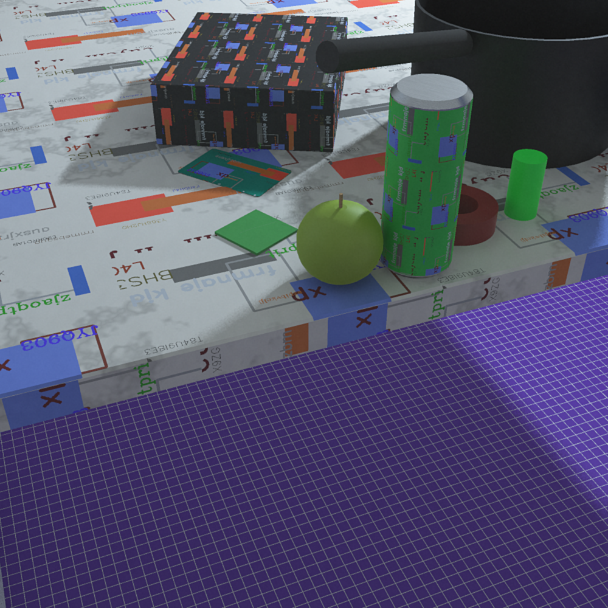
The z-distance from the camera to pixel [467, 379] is 1650mm.
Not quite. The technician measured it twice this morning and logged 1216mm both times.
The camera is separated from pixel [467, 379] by 1216mm.
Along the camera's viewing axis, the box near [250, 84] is 536mm out.
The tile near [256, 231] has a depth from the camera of 469mm.
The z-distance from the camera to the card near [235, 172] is 529mm.
